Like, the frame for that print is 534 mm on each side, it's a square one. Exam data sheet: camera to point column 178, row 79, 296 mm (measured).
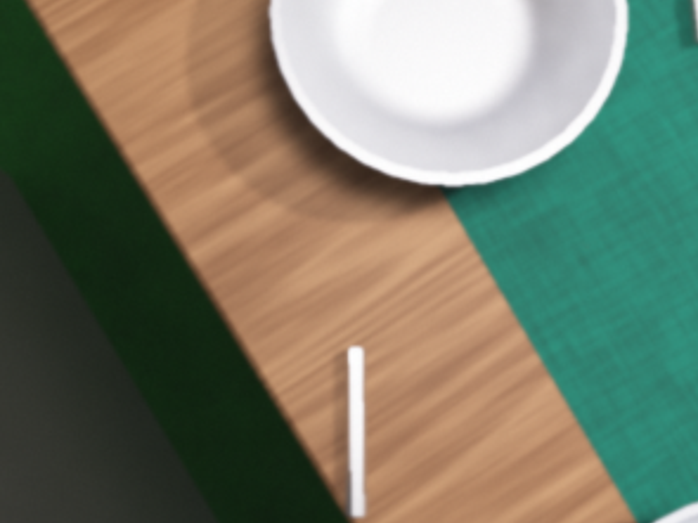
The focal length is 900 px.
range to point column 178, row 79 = 296 mm
